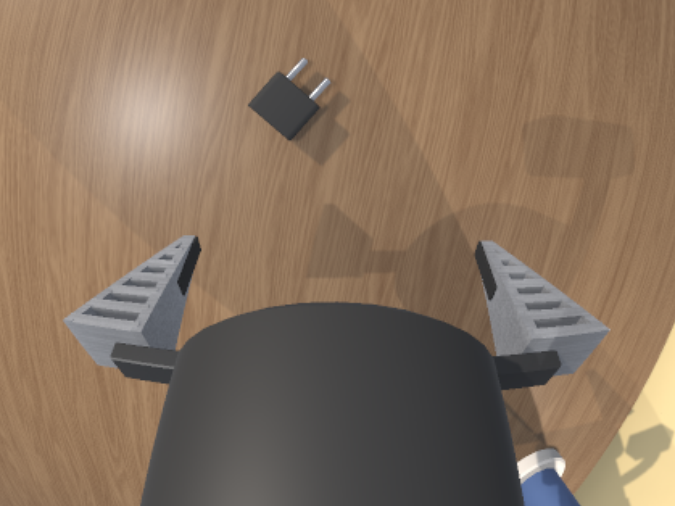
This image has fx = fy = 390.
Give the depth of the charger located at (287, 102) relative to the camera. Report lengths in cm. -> 21.8 cm
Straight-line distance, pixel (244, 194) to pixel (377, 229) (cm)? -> 9.3 cm
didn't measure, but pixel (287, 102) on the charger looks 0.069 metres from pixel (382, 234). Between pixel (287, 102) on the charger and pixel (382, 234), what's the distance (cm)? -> 11 cm
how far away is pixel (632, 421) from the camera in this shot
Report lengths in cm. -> 40.8 cm
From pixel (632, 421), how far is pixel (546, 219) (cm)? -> 38.7 cm
